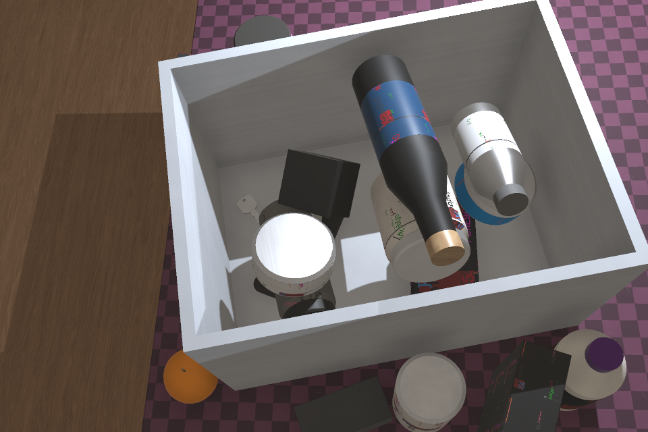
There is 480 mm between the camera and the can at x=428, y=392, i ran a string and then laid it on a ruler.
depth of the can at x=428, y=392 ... 480 mm
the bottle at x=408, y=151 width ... 46 mm
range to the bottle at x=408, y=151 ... 465 mm
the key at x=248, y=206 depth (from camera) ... 652 mm
